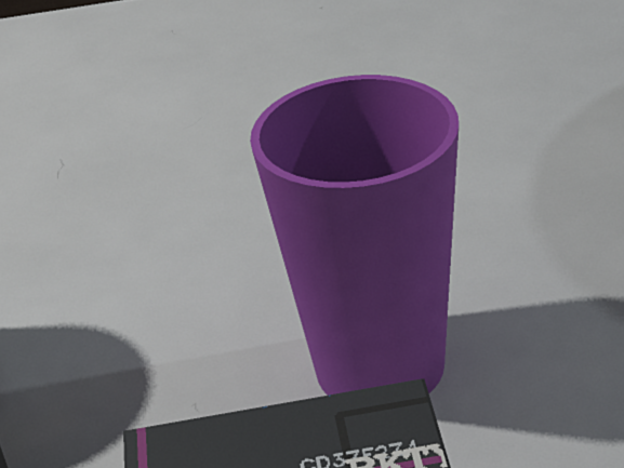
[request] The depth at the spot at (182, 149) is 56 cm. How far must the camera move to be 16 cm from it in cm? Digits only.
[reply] 40
